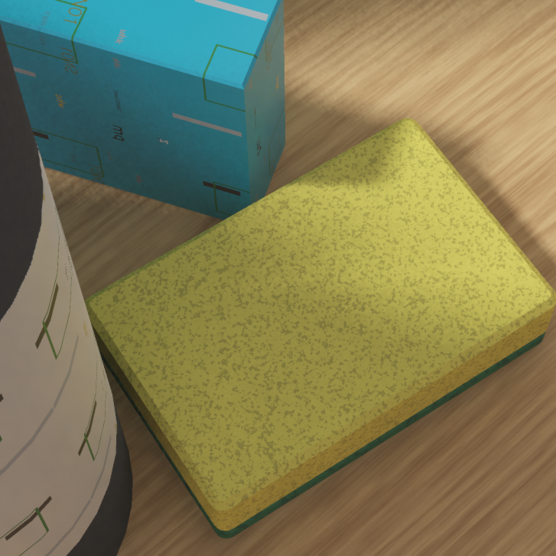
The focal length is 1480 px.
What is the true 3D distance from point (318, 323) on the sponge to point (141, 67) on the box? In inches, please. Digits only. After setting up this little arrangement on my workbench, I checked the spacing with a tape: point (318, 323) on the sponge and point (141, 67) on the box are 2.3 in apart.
2.3
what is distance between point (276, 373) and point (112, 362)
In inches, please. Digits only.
1.3
